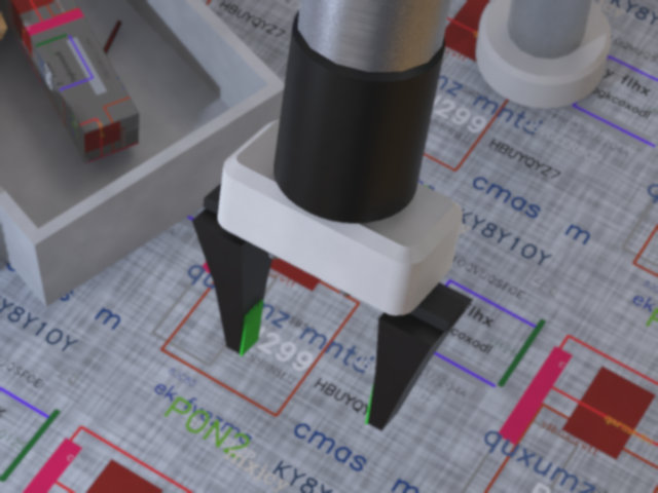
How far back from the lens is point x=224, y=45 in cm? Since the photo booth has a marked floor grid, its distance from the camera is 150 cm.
150 cm

